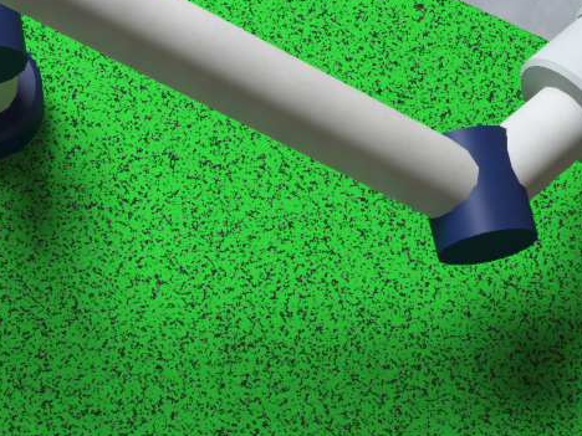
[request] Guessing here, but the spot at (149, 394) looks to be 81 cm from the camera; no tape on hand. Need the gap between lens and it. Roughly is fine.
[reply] approximately 109 cm
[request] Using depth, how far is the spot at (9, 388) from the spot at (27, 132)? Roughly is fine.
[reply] approximately 15 cm
